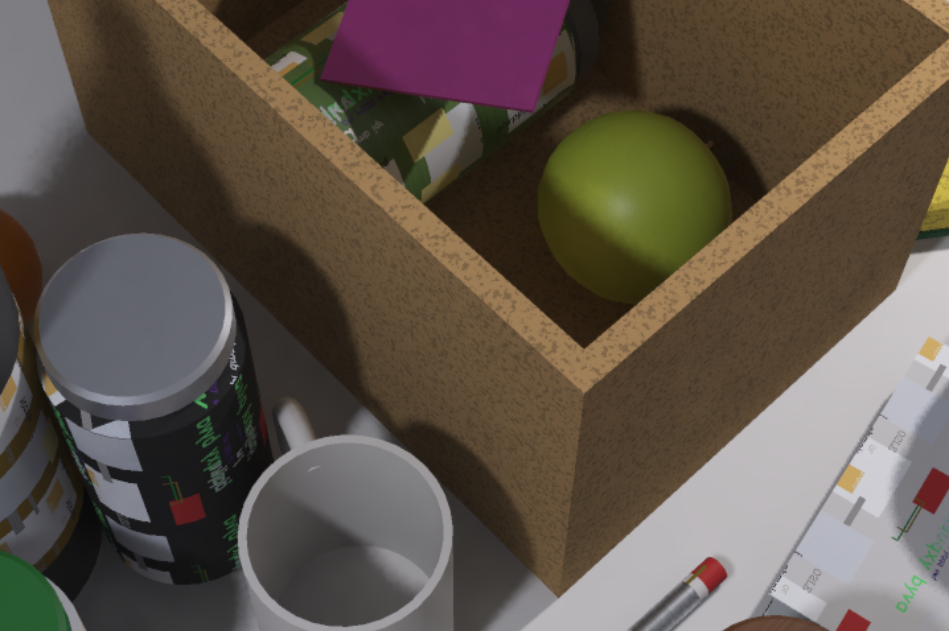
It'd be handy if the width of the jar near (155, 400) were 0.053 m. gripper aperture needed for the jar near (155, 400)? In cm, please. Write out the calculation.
Depth ~ 59.6 cm
Opposite edges: (61, 429), (257, 389)
Size in pixels = sqrt((257 - 61)**2 + (429 - 389)**2) = 200 px
Focal length ~ 1790 px
Actual size = depth * size in pixels / focal length = 59.6 * 200 / 1790 = 6.7 cm
